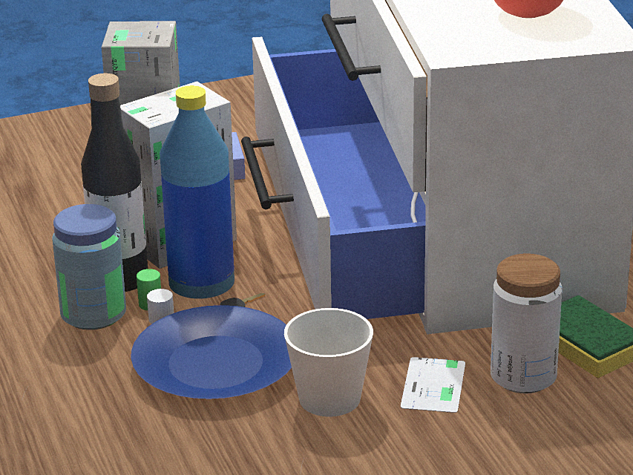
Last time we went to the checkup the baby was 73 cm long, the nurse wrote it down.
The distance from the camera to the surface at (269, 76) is 201 cm.
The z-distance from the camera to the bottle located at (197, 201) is 181 cm.
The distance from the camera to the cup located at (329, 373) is 164 cm.
